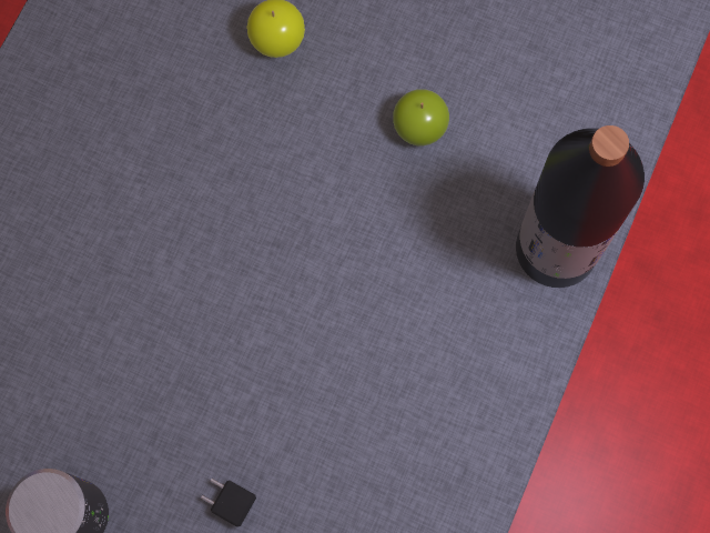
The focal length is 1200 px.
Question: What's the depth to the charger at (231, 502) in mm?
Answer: 1201 mm

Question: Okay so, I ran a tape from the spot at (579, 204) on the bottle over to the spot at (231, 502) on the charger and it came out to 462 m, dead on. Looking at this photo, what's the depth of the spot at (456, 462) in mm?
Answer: 1222 mm

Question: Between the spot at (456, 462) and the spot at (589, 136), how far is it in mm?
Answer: 382 mm

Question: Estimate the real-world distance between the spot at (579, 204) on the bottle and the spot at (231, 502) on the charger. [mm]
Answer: That 462 m doesn't fit this picture. I'd estimate 462 mm.

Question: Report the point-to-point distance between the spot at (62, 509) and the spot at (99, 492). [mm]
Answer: 91 mm

